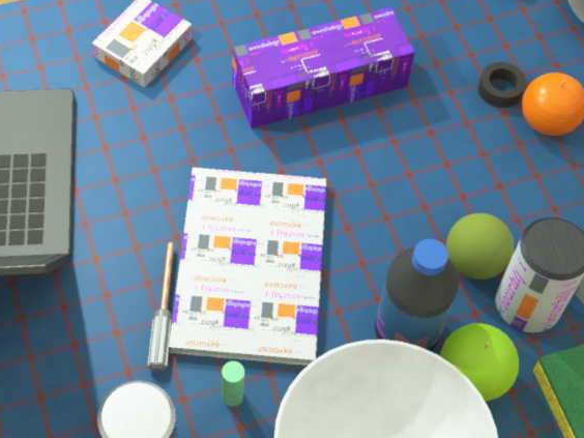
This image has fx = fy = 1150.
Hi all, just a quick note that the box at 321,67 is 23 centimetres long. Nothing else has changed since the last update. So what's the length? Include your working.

Physical size = 23.0 cm (as stated)
Answer: 23.0 cm
